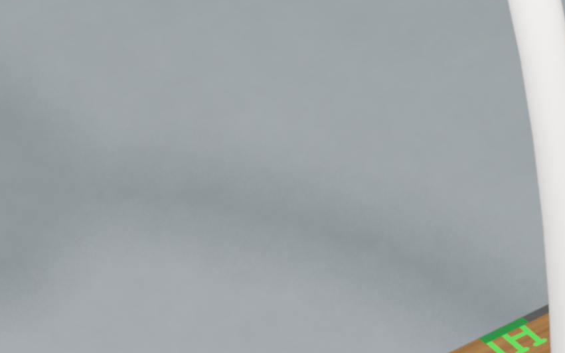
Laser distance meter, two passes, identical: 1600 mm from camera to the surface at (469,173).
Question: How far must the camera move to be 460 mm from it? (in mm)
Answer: That would be 1140 mm.

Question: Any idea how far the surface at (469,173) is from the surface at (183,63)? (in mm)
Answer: Straight line: 184 mm.

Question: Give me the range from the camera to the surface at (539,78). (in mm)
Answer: The camera is 557 mm from the surface at (539,78).

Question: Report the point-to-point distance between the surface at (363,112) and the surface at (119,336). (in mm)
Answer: Straight line: 224 mm.

